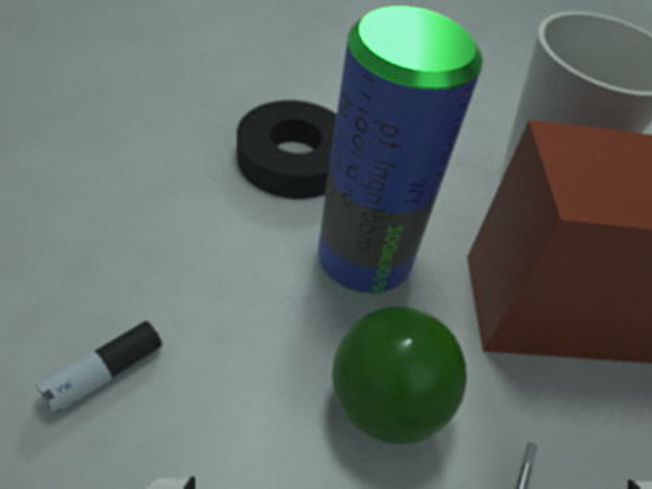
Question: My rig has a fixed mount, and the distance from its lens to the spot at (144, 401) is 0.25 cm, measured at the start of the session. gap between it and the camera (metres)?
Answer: About 0.254 m, going by the photo. Is 0.25 cm a typo?

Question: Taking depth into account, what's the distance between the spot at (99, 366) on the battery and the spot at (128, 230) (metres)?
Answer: Roughly 0.09 m.

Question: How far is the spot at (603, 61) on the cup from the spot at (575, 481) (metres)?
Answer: Approximately 0.242 m.

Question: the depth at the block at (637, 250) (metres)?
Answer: It's about 0.224 m away.

